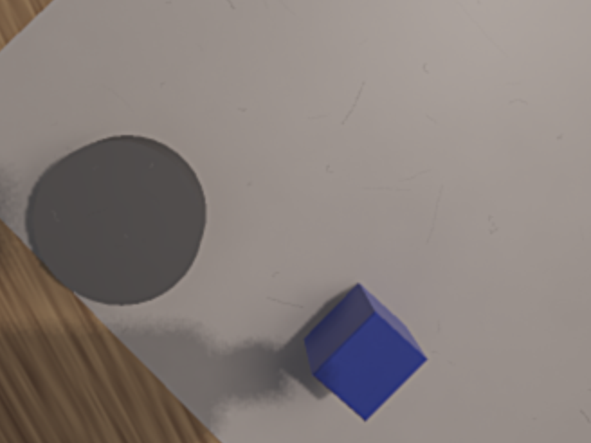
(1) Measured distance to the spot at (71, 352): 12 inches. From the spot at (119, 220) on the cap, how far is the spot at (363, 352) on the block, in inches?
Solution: 3.8 inches
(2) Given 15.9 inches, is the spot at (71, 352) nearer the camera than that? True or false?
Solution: true
